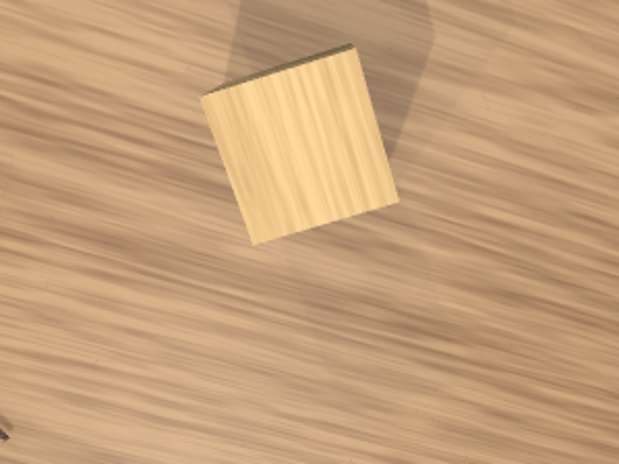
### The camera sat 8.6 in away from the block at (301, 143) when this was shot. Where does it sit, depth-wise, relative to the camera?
8.6 in

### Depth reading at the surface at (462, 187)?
About 10.7 in

